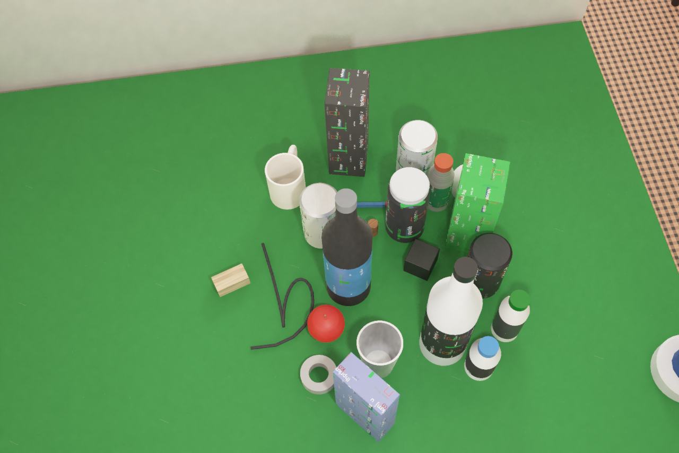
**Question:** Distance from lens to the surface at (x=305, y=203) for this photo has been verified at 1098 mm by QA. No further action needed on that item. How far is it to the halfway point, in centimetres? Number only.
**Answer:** 54.9

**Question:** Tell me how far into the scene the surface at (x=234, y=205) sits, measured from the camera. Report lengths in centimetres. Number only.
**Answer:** 122.7

